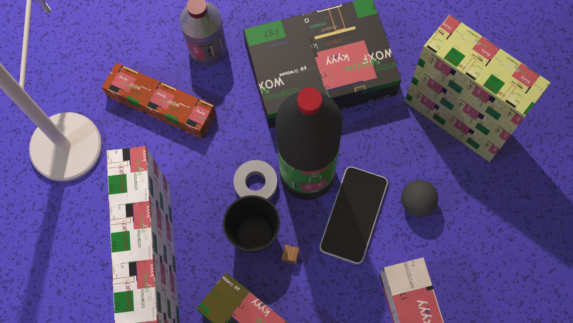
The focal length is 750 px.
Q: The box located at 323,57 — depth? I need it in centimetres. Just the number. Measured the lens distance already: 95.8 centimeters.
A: 95.8
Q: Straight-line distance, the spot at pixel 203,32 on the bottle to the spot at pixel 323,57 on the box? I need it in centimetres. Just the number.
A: 15.5
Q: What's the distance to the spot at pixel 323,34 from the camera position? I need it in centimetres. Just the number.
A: 96.8
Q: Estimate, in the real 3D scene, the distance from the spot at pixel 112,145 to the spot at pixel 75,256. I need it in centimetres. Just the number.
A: 15
